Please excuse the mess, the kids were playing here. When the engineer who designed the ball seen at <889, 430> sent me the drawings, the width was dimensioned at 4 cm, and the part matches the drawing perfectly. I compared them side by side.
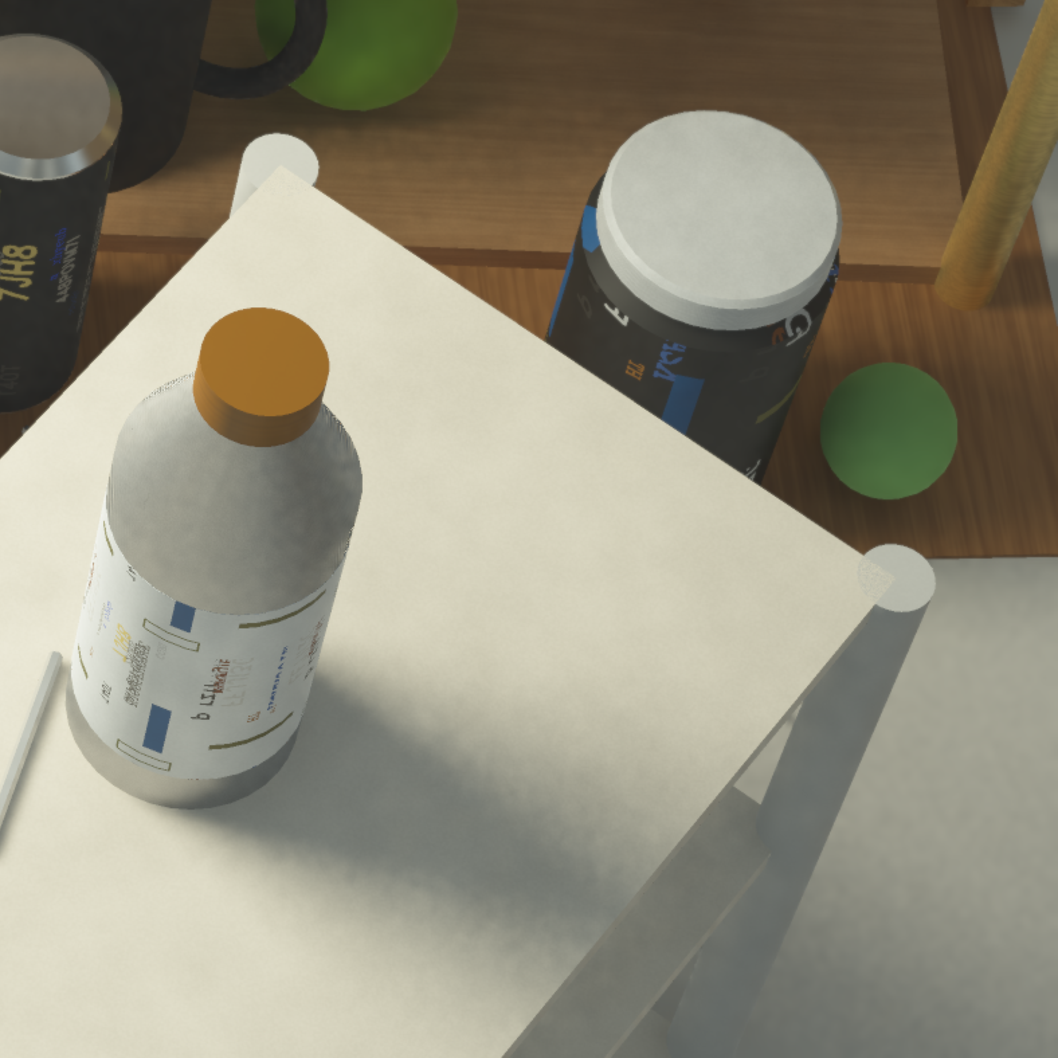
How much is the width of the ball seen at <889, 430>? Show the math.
True size ≈ 4.0 cm (given)
No estimate is needed, so the answer is 4.0 cm.
